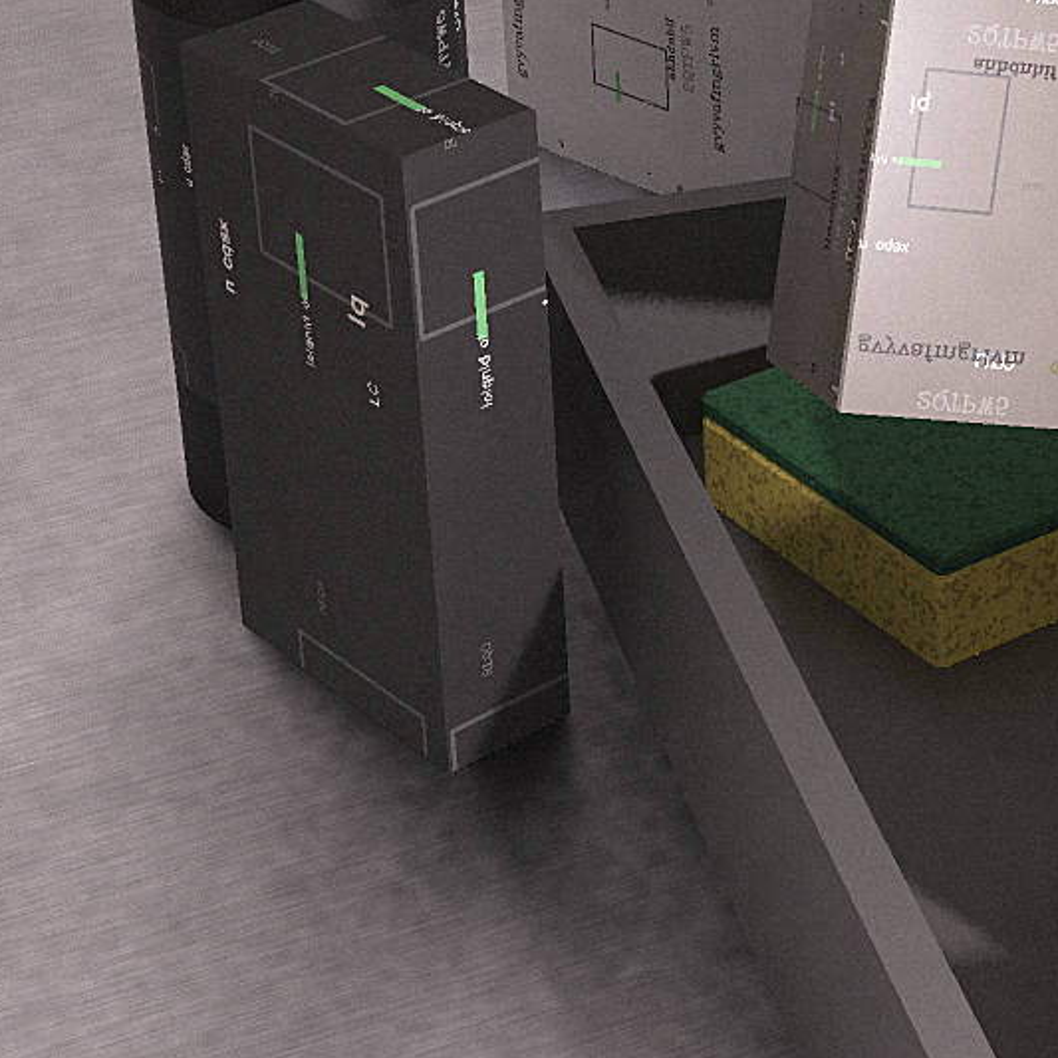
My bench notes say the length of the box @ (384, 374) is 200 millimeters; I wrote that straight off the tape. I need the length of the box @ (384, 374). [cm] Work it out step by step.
True size = 20.0 cm, as given
No estimate is needed, so the answer is 20.0 cm.
